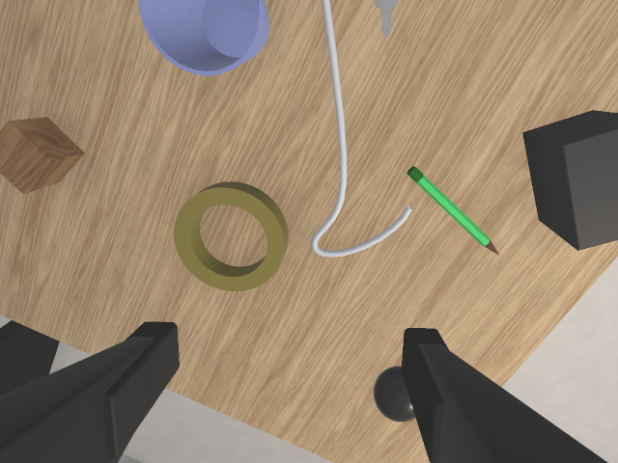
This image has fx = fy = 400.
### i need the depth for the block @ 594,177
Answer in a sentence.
In camera coordinates, the block @ 594,177 has a depth of 28.1 centimeters.

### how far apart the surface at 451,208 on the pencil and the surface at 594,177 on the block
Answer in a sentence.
In the real scene, the surface at 451,208 on the pencil and the surface at 594,177 on the block are separated by 11.9 centimeters, point to point.

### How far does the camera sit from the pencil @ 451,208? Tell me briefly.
The pencil @ 451,208 sits 37.2 centimeters from the camera.

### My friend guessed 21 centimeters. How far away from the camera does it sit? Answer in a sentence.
The distance between the lens and the pencil @ 451,208 is 37.2 centimeters.

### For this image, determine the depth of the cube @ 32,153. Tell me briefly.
The camera depth at the cube @ 32,153 is 36.6 centimeters.

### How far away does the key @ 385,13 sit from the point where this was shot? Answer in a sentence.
The distance between the lens and the key @ 385,13 is 32.9 centimeters.

